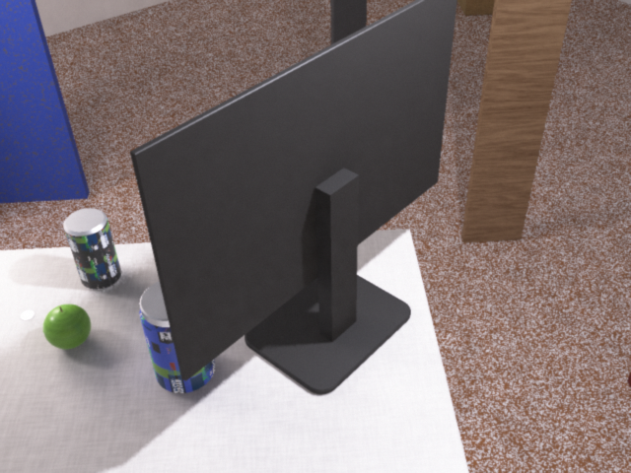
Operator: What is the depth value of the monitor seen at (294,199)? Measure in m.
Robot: about 0.872 m
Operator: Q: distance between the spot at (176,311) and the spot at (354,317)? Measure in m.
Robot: about 0.354 m
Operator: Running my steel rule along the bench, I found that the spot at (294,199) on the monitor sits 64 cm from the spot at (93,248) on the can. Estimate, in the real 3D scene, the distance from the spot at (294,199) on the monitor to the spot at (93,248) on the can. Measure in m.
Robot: 0.64 m
